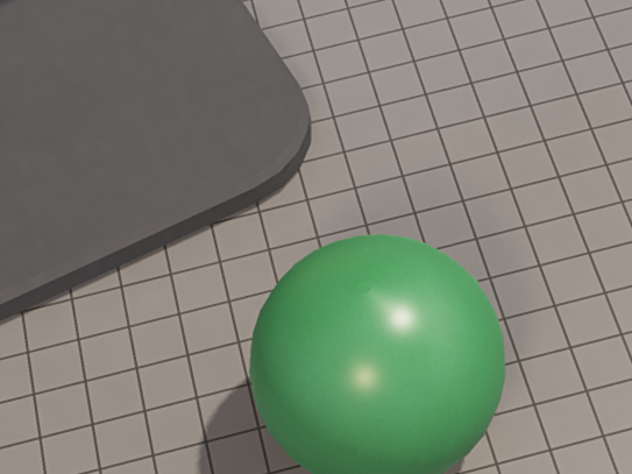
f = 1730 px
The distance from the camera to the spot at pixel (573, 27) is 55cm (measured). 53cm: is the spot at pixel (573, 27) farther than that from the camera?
Yes

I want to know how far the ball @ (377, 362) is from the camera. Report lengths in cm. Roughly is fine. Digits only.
41

